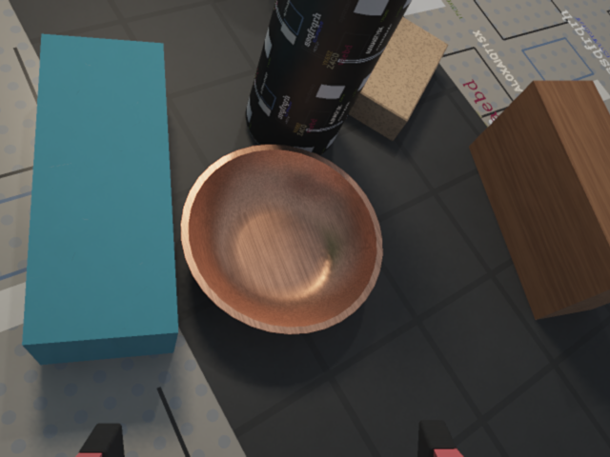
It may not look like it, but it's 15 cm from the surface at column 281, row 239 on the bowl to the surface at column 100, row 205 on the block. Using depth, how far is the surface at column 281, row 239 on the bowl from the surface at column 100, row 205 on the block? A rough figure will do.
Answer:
The surface at column 281, row 239 on the bowl and the surface at column 100, row 205 on the block are 15 cm apart.
